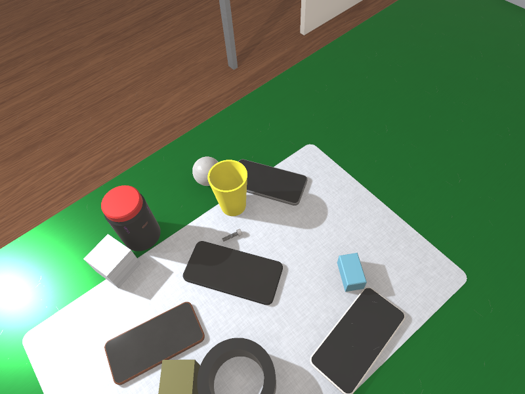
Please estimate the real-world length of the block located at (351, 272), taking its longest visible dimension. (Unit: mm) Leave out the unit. 58
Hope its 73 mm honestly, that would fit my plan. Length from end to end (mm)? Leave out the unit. 58
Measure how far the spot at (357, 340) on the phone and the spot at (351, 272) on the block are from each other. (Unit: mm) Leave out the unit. 103
